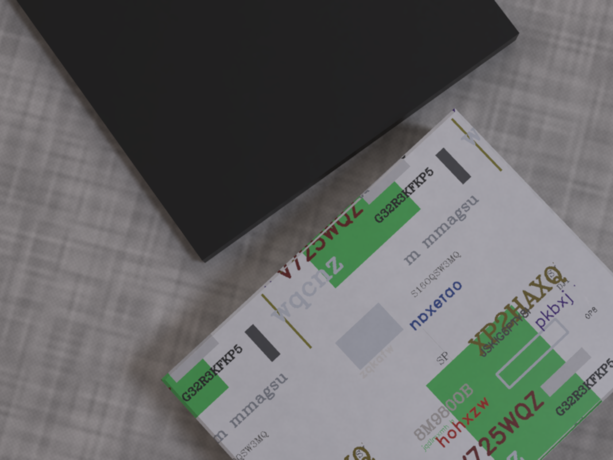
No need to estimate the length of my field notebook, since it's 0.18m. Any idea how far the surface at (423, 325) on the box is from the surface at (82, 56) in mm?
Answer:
That's roughly 112 mm.
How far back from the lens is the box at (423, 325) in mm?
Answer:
The depth is 285 mm.
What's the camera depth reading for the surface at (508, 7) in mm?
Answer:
Maybe 324 mm.
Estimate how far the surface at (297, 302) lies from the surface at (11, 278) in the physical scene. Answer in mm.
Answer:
roughly 81 mm
